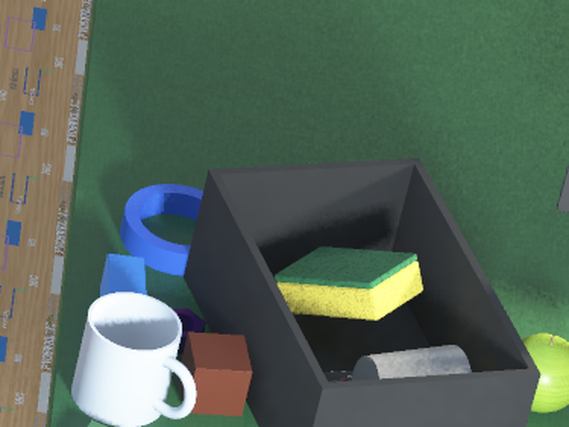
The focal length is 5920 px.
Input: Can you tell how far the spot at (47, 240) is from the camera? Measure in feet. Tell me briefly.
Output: The depth of the spot at (47, 240) is 21.3 feet.
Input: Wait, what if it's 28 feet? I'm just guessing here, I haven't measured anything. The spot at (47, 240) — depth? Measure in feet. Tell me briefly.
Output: The distance from the camera to the spot at (47, 240) is 21.3 feet.
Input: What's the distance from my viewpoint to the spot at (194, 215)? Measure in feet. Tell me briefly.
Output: The spot at (194, 215) is at a depth of 17.3 feet.
